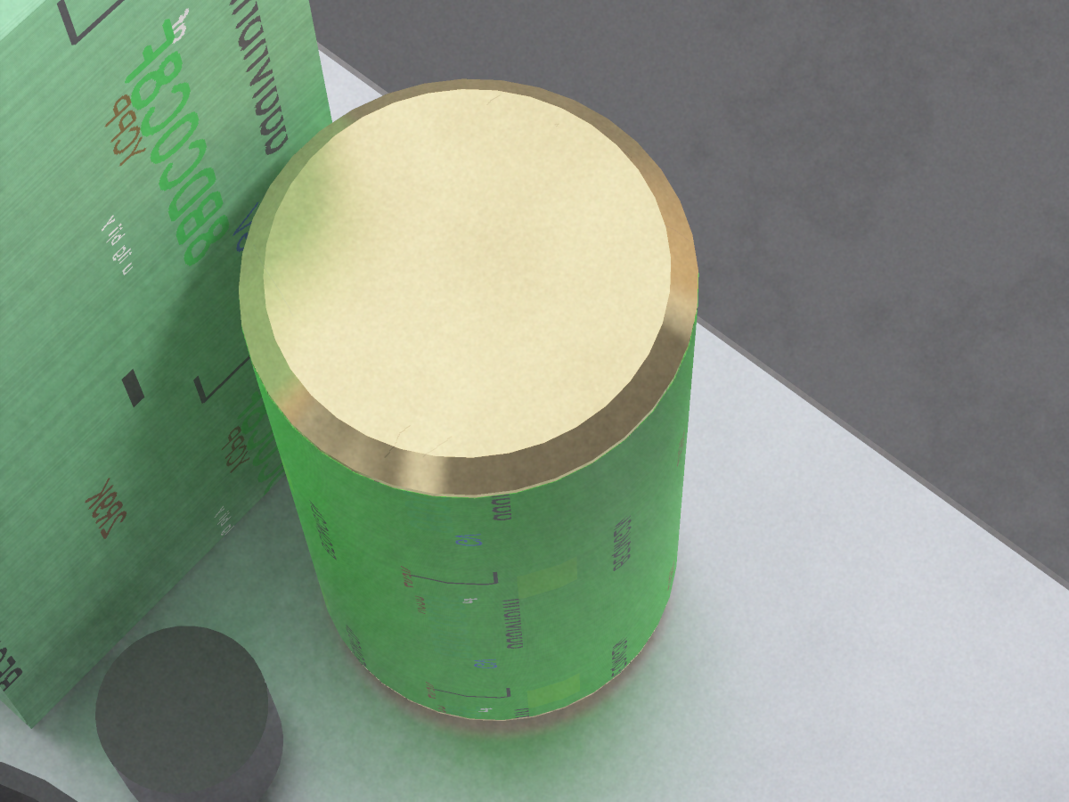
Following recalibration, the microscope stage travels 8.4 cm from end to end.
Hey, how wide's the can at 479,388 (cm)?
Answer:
6.6
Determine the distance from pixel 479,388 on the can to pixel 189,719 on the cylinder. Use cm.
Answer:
11.4
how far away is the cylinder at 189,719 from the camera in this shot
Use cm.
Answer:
44.8
